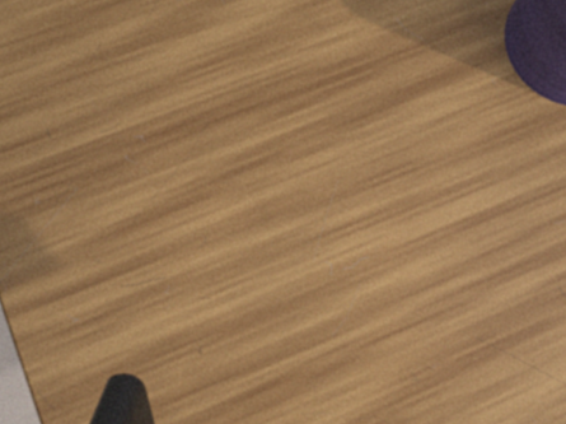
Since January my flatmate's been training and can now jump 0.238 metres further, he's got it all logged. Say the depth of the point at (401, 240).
0.254 metres
